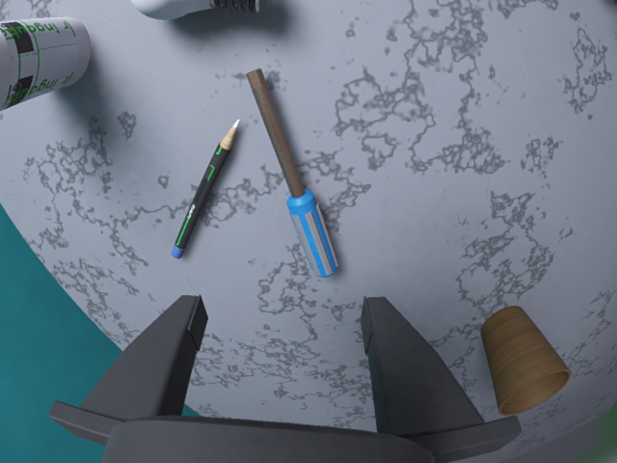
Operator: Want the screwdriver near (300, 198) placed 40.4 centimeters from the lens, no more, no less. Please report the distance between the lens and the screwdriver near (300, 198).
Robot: 20.1 centimeters
